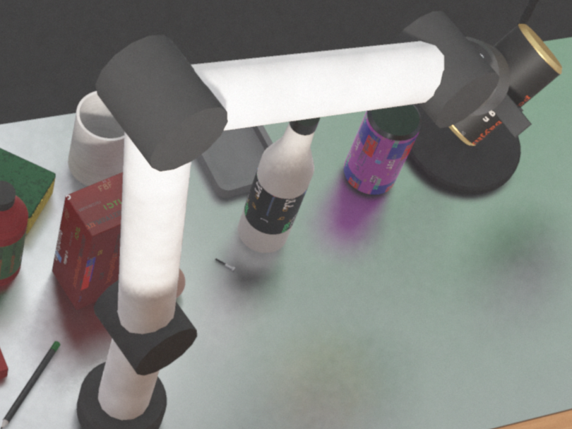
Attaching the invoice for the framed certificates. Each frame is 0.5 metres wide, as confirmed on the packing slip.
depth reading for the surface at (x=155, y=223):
1.3 metres
